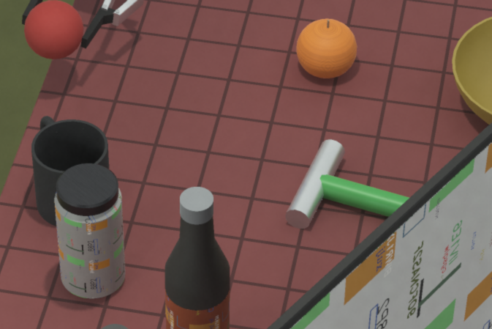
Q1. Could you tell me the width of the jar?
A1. For the jar, the width is 0.06 m.

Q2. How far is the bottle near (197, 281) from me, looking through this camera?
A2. The range from the camera to the bottle near (197, 281) is 1.76 m.

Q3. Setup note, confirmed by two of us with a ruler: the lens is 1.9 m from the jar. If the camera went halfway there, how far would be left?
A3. That comes to 0.95 m.

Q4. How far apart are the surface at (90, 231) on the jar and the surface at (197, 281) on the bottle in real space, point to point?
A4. Straight-line distance, the surface at (90, 231) on the jar to the surface at (197, 281) on the bottle: 0.16 m.

